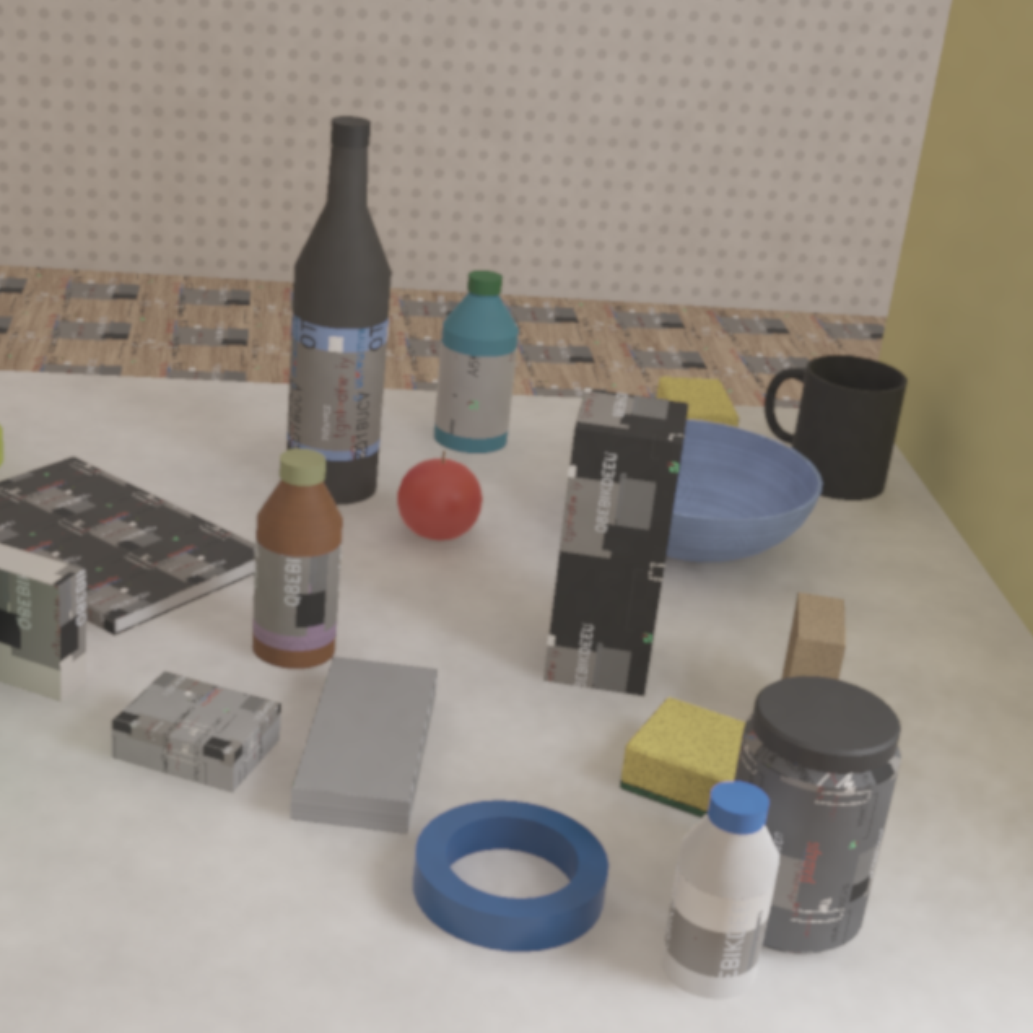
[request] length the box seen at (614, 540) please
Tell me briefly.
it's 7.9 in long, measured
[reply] Based on your figure, 7.9 in.
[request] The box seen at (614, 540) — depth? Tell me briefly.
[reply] The depth is 47.1 in.
